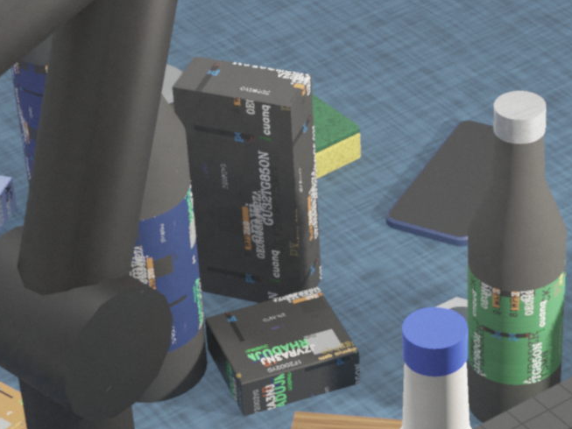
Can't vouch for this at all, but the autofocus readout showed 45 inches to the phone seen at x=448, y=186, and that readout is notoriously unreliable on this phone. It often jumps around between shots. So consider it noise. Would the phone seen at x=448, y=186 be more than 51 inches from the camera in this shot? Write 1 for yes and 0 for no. 1
